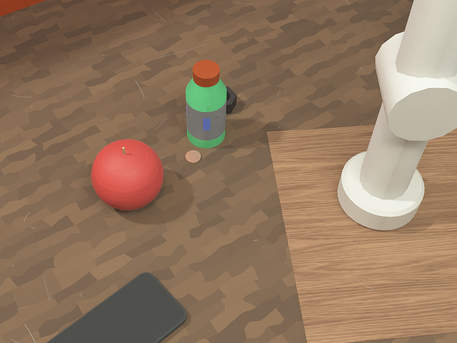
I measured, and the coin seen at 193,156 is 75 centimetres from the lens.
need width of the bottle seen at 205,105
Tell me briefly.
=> 4.5 centimetres wide.
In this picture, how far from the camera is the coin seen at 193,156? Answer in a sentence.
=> That's 75 centimetres.
